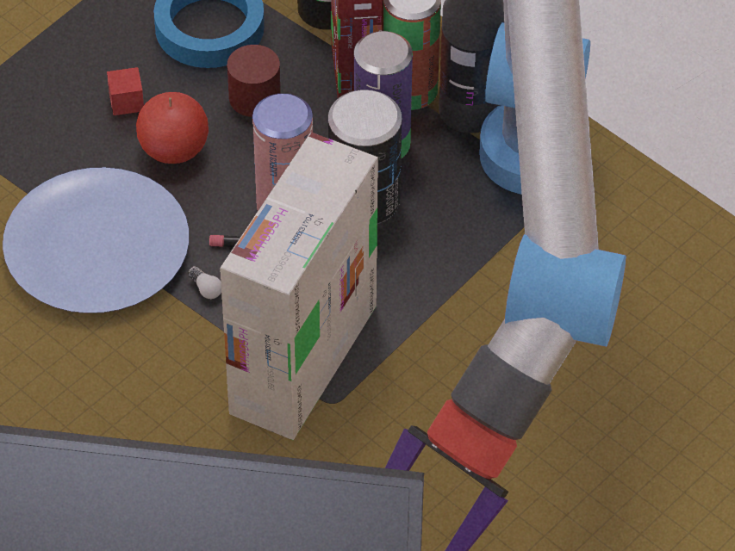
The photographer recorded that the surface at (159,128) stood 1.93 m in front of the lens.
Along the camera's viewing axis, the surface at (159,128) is 1.93 m out.
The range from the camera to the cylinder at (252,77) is 1.97 m.
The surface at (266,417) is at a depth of 1.81 m.
